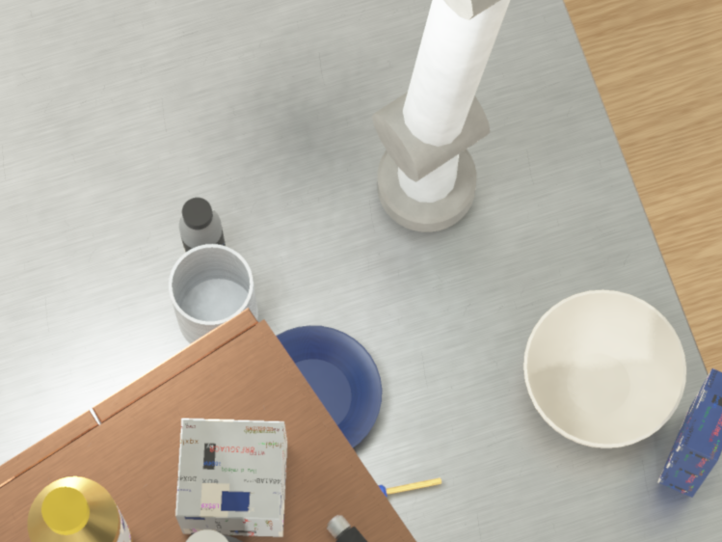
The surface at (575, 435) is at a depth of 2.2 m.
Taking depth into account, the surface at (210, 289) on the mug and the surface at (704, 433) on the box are 0.6 m apart.
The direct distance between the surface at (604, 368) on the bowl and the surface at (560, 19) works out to 0.4 m.
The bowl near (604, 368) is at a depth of 2.3 m.
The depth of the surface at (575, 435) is 2.2 m.
